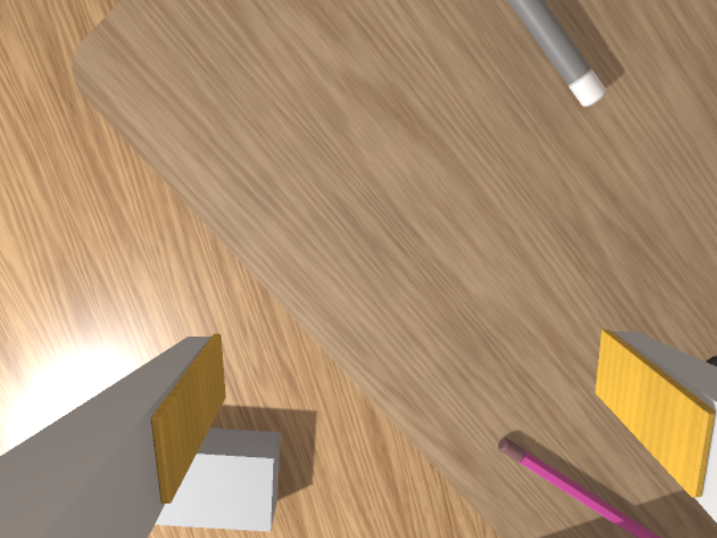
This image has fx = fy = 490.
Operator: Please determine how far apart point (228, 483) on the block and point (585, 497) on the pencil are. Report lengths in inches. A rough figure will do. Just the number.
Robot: 7
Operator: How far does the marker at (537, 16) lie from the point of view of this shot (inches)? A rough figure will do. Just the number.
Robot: 8
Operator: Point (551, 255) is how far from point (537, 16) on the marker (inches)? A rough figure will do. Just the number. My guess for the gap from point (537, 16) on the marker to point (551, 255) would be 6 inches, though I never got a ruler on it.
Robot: 4
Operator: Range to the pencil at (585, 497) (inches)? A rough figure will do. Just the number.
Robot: 11
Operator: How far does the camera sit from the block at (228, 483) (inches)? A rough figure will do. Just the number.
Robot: 10
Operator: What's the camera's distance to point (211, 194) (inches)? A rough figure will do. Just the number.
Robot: 9
